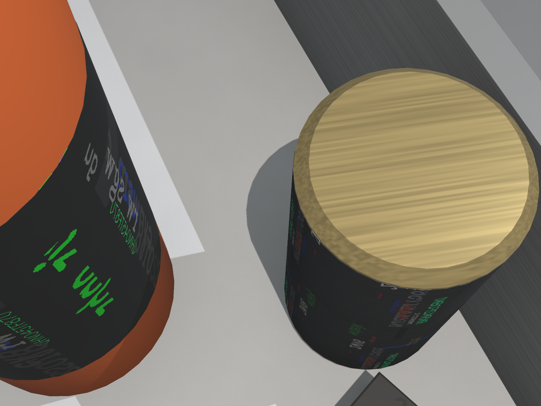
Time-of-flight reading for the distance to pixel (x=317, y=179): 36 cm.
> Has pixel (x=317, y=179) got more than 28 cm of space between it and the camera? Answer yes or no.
yes
